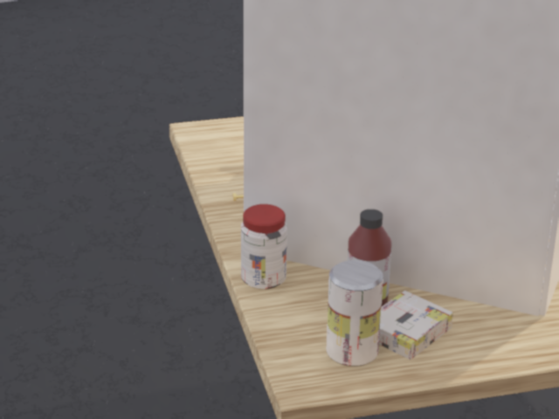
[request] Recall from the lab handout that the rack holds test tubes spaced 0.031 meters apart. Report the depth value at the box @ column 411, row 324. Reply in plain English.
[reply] Relative to the camera, the box @ column 411, row 324 sits at a depth of 1.7 meters.
